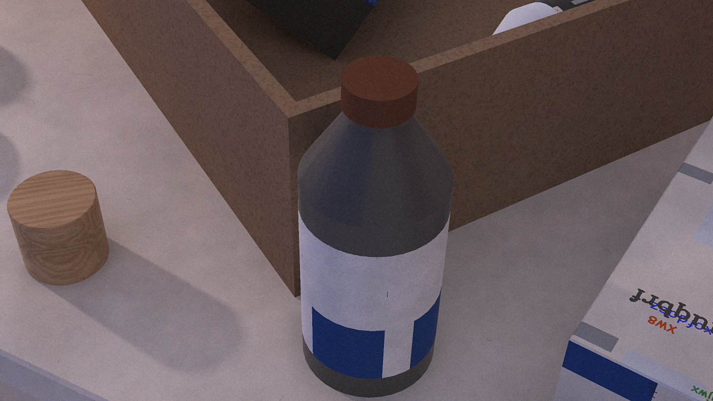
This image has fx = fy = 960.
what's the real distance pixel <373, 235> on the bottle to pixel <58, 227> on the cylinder ~182 mm
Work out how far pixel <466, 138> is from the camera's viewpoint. ~499 mm
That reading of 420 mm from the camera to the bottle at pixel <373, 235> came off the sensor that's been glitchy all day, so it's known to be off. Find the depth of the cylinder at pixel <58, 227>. ~480 mm
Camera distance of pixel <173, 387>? ~463 mm
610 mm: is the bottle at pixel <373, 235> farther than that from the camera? no
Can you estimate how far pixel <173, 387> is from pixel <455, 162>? ~183 mm
